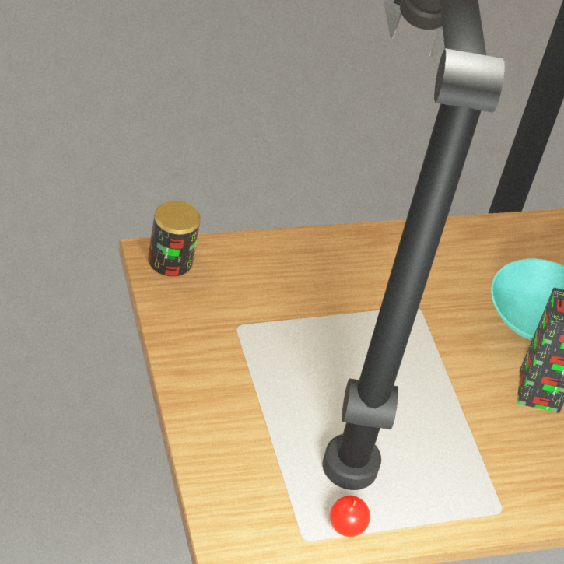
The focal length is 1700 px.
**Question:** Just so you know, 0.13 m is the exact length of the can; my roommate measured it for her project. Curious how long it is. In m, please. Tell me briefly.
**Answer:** It's 0.13 m.

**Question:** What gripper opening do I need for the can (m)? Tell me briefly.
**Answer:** 0.08 m

